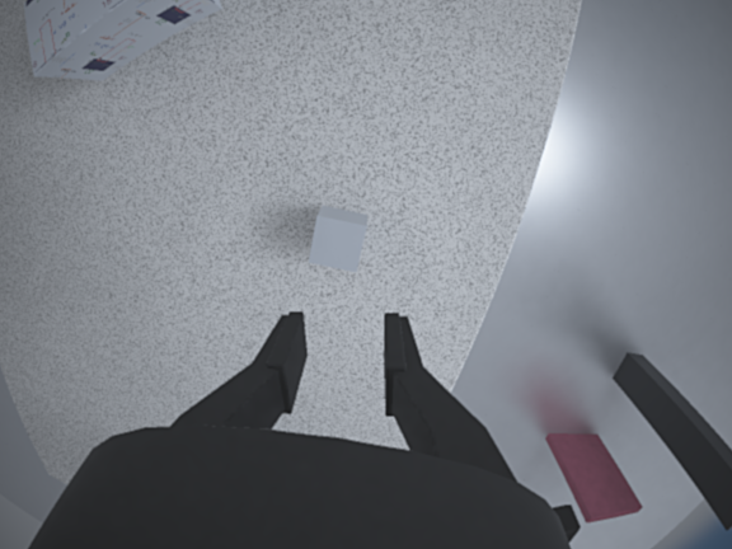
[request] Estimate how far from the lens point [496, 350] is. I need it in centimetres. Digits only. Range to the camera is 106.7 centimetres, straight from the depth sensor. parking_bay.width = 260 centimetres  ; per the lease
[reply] 106.7
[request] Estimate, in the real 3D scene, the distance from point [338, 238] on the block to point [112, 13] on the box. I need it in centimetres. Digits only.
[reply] 14.3
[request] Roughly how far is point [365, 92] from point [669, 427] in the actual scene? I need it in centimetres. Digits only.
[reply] 127.7
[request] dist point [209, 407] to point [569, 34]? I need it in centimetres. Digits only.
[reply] 22
